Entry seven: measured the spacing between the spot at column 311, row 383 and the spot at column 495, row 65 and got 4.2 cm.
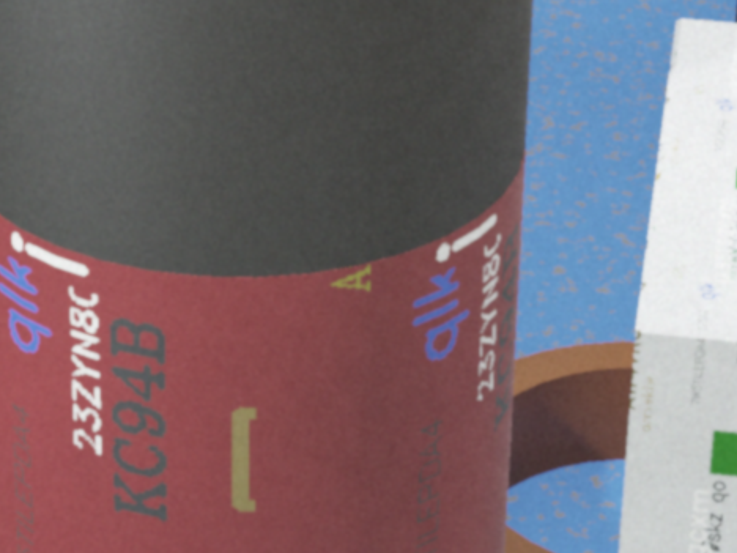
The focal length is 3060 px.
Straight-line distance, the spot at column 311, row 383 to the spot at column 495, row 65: 4.2 cm.
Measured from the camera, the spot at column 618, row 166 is 62.4 cm away.
